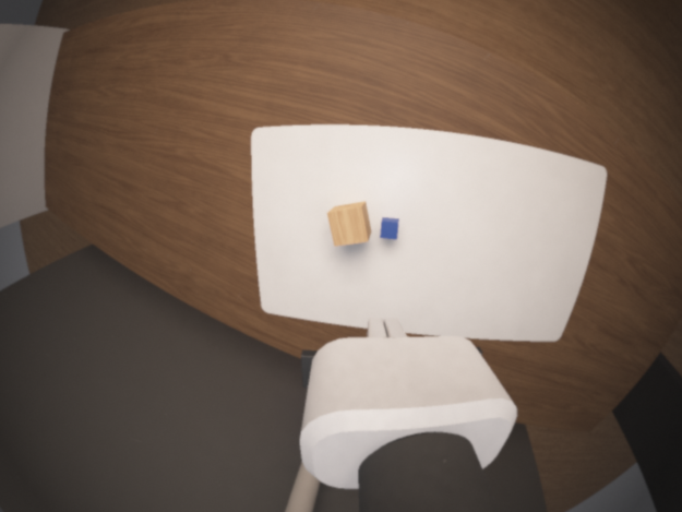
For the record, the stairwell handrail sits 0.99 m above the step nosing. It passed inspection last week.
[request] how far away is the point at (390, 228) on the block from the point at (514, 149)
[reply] approximately 0.199 m
